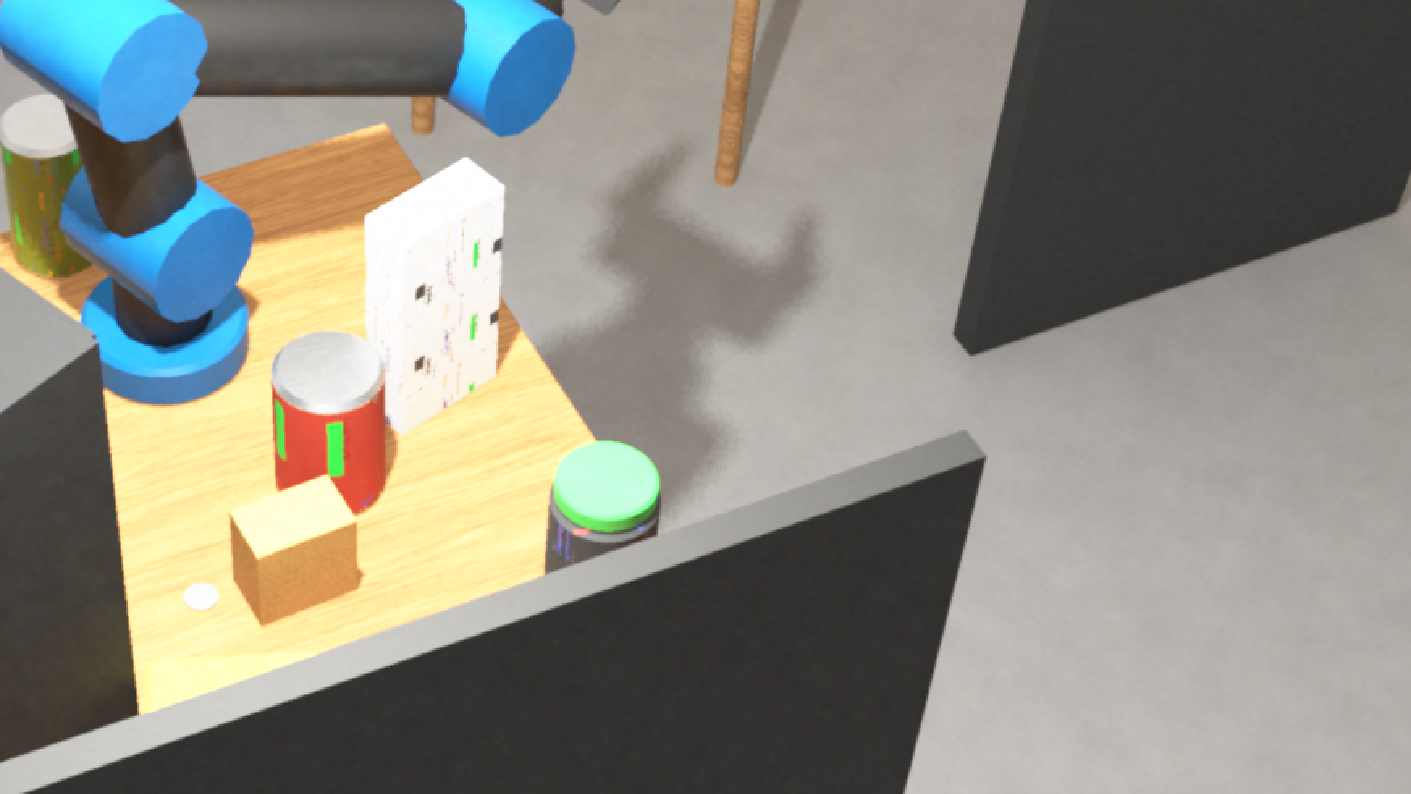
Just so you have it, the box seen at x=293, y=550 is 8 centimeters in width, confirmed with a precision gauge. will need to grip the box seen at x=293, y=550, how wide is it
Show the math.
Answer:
True span = 8.0 cm (given)
There's nothing to calculate: the width is 8.0 cm.
